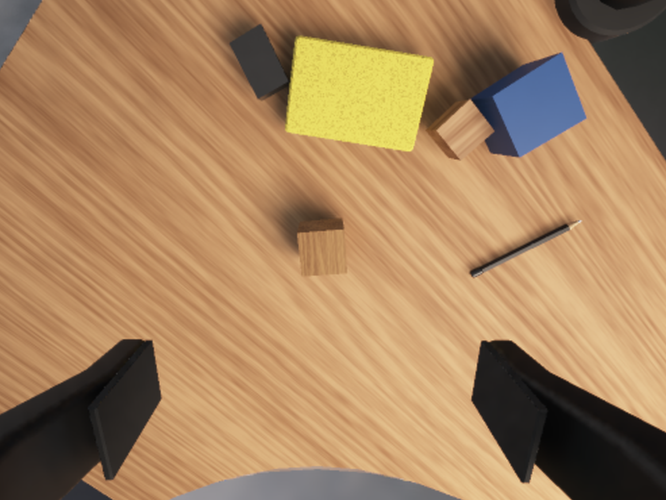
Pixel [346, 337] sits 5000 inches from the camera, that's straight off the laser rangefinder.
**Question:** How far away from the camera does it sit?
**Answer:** About 16.1 inches, going by the photo. Is 5000 inches a typo?

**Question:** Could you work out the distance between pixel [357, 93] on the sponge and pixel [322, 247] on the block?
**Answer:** That's roughly 5.3 inches.

